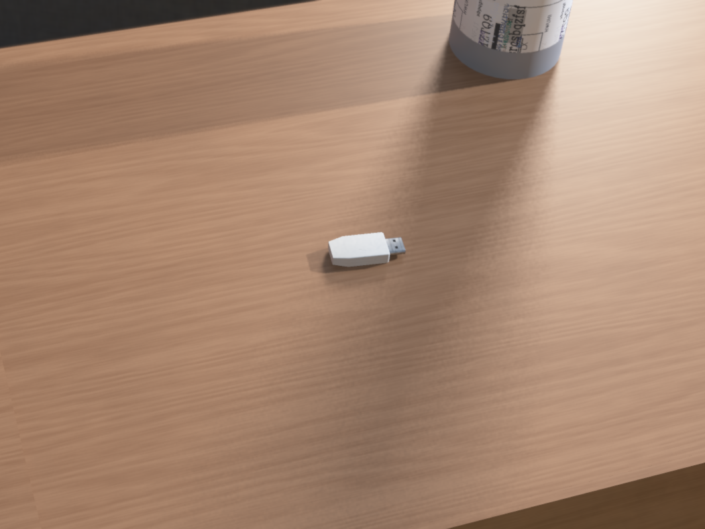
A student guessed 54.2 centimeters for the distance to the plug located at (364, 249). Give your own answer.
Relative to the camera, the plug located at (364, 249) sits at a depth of 55.5 centimeters.
